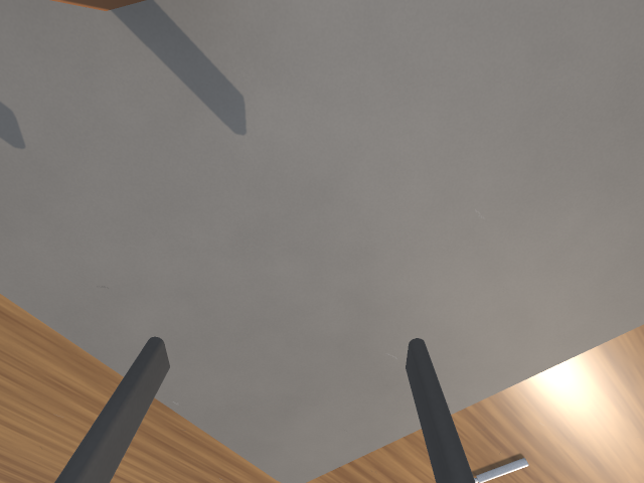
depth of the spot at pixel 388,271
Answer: roughly 13.4 centimeters
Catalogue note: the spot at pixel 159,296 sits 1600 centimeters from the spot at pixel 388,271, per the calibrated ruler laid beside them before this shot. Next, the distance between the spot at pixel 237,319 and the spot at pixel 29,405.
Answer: roughly 10.9 centimeters
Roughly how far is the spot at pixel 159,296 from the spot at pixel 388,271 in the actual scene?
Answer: It looks closer to 8.7 centimeters, so I'd double-check that 1600 centimeters.
